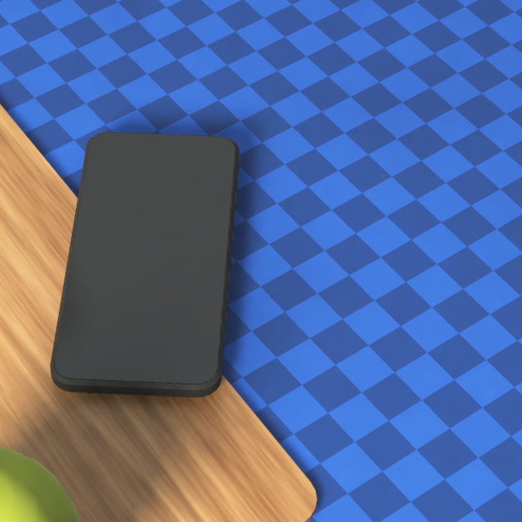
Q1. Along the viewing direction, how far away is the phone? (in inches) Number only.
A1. 28.3

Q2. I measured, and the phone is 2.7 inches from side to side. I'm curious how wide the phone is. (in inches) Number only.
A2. 2.7

